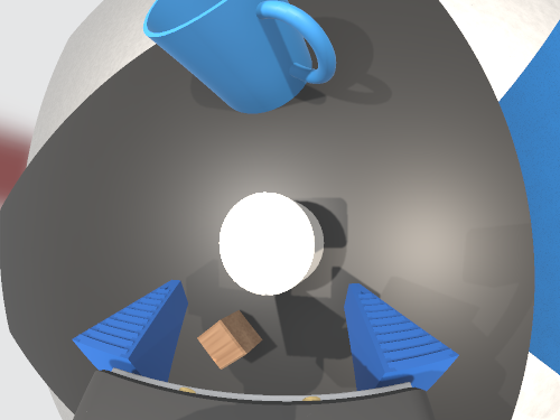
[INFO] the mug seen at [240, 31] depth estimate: 3.9in
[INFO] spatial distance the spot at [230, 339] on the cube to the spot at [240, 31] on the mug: 6.9in
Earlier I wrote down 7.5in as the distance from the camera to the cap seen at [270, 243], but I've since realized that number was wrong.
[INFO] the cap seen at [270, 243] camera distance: 5.2in
